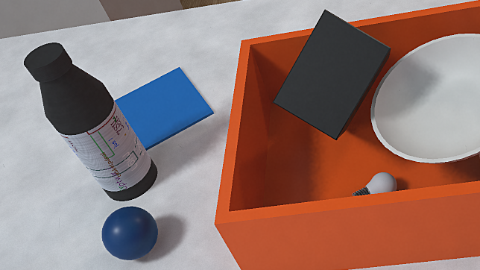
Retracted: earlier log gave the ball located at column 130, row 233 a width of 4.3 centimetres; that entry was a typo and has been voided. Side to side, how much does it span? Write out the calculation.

Depth ≈ 42.5 cm
Endpoints: (101, 233), (157, 233)
Size in the image = 157 - 101 = 56 px
Focal length ≈ 540 px
Actual size = depth × size in the image / focal length = 42.5 × 56 / 540 = 4.4 cm
